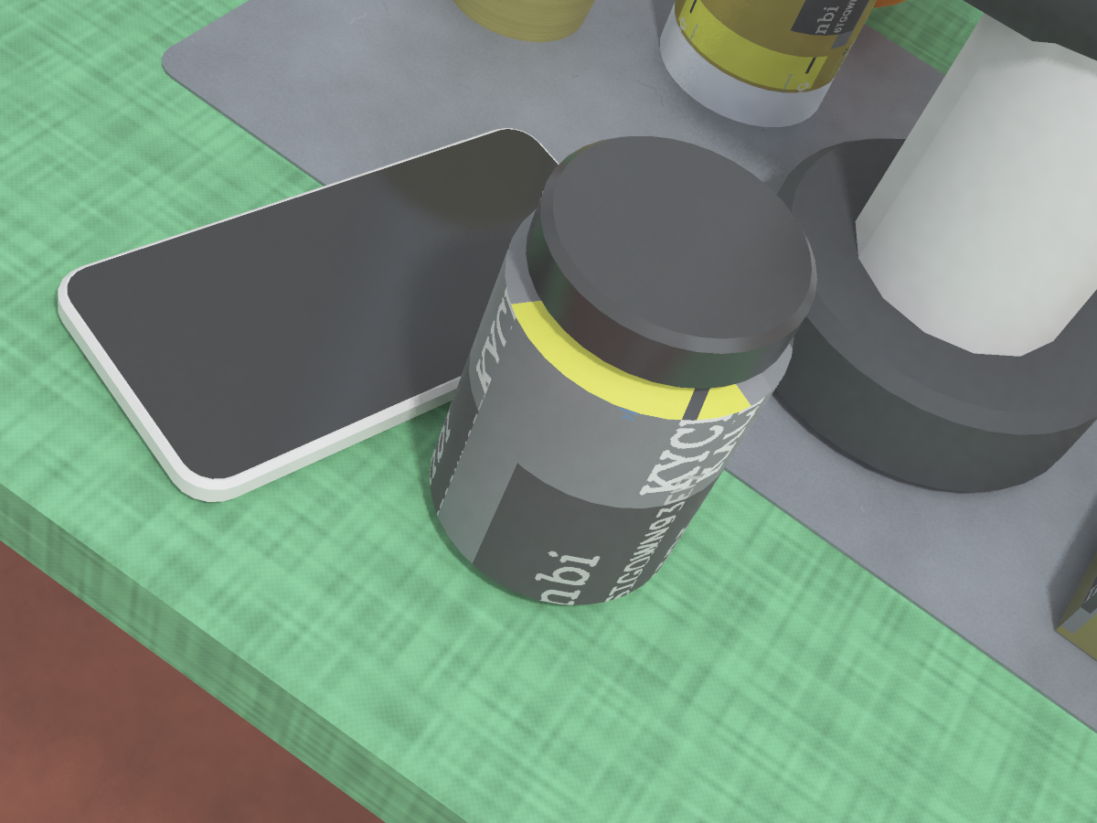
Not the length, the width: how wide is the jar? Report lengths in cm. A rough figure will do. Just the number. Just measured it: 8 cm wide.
8
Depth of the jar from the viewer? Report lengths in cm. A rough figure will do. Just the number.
38
